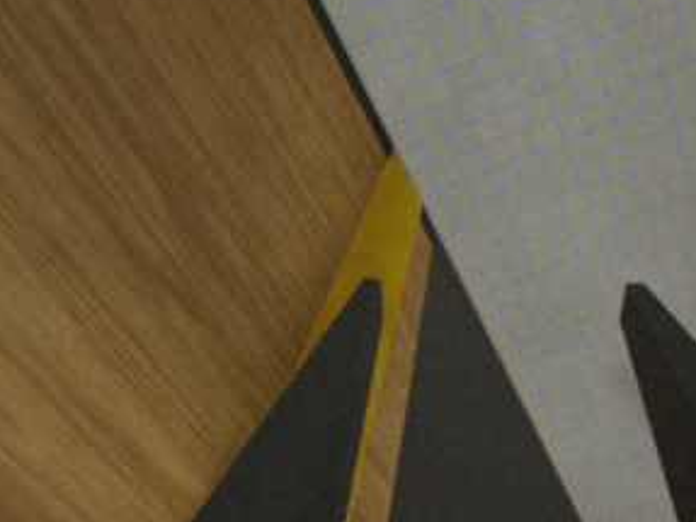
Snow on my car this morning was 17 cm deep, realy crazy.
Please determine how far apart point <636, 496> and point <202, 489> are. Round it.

32 cm

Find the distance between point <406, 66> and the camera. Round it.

22 cm

